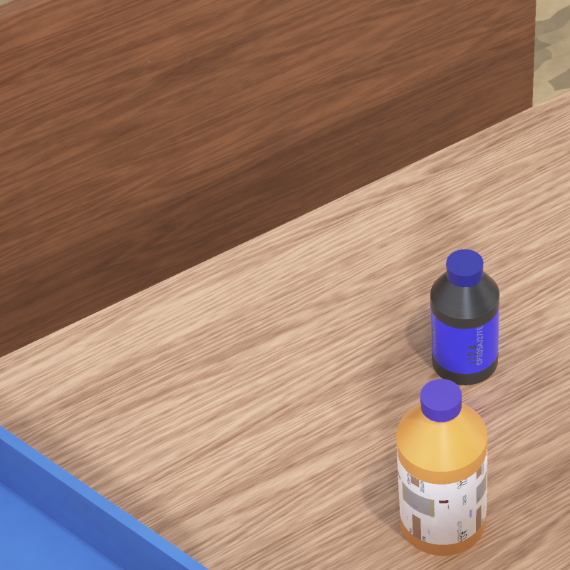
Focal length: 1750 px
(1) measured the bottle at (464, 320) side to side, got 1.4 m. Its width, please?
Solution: About 0.05 m, going by the photo. Is 1.4 m a typo?
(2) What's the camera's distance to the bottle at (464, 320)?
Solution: 1.42 m
